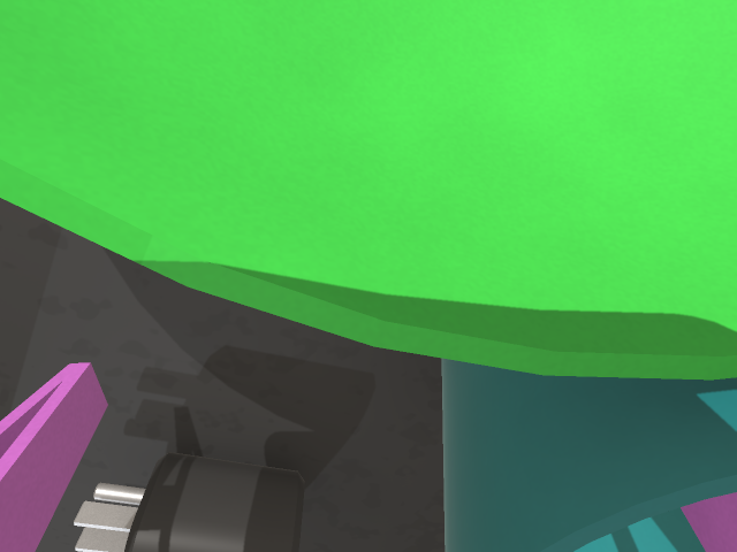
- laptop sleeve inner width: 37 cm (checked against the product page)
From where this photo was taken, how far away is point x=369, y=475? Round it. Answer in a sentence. The camera sees point x=369, y=475 at a depth of 17 cm.
